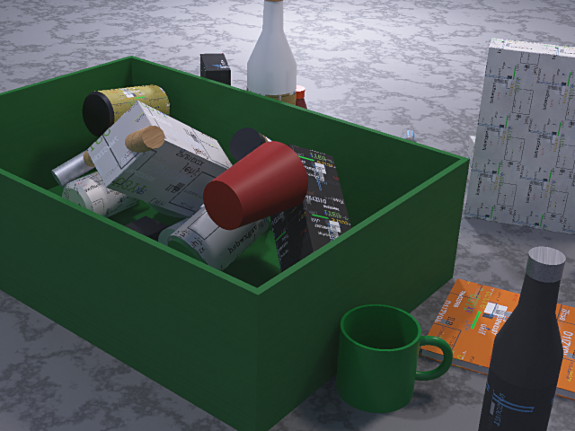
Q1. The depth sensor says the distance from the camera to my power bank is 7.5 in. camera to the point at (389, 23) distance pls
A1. 87.5 in

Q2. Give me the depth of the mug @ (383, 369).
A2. 33.2 in

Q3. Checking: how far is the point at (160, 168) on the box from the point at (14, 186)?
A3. 6.4 in

